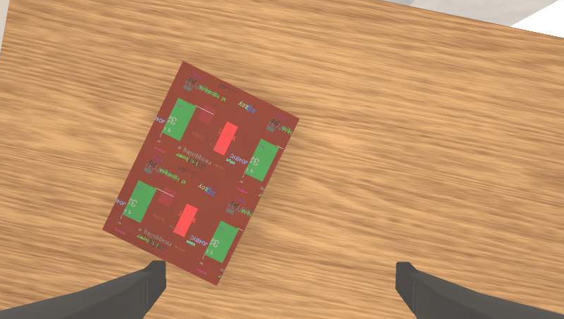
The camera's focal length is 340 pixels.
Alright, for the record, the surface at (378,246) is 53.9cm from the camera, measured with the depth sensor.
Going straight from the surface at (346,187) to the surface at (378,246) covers 10.7cm.
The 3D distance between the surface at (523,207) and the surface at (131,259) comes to 63.5cm.
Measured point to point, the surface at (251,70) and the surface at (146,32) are 17.6cm apart.
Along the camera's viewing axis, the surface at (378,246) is 53.9cm out.
